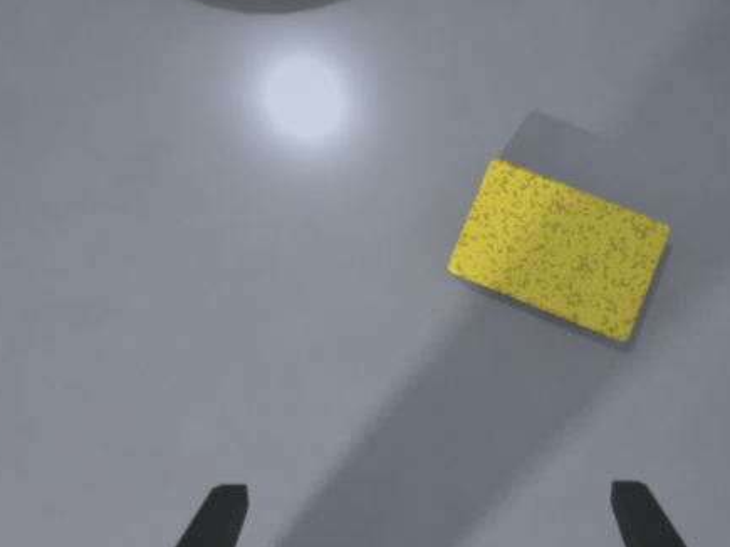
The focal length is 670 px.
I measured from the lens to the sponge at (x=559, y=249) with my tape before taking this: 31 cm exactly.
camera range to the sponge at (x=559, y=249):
31 cm
